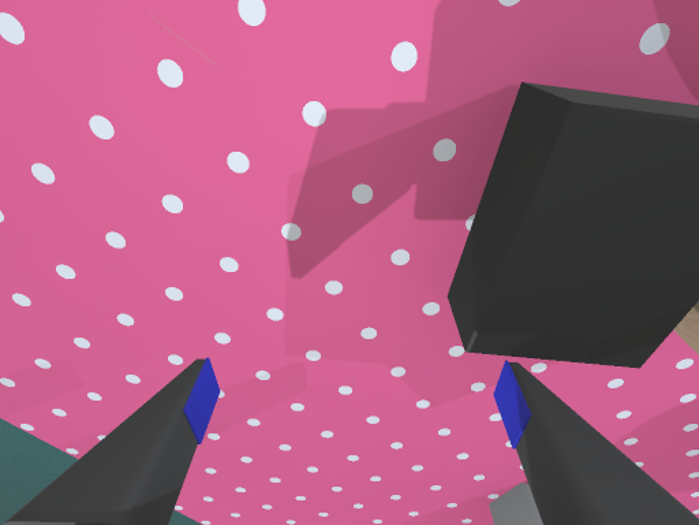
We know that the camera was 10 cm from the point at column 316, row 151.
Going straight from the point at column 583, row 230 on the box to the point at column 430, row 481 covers 18.2 cm.
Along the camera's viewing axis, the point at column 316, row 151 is 10 cm out.
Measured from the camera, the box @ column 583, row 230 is 8.2 cm away.
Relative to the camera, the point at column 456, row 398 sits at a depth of 16.2 cm.
